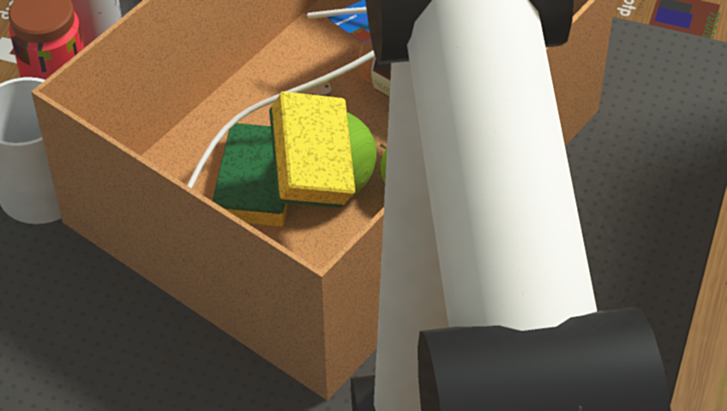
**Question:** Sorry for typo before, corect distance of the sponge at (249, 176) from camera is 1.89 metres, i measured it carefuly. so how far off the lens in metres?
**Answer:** 1.89 metres from the camera.

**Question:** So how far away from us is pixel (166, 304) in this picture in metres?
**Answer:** The depth is 1.82 metres.

